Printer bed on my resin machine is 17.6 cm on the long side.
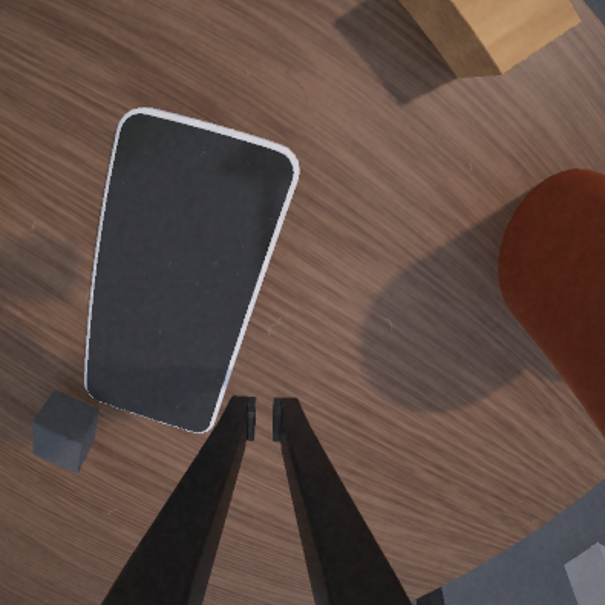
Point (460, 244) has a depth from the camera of 16.5 cm.
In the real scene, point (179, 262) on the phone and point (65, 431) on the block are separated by 11.1 cm, point to point.
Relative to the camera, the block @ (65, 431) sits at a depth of 18.3 cm.
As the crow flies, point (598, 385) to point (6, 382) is 27.9 cm.
